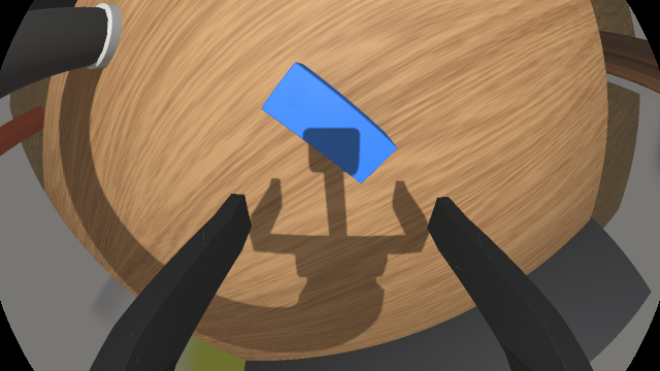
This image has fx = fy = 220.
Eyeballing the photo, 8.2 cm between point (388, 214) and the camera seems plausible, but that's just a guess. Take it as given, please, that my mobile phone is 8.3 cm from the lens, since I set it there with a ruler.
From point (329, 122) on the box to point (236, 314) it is 47.6 cm.
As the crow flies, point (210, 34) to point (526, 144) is 38.7 cm.
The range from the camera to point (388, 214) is 25.4 cm.
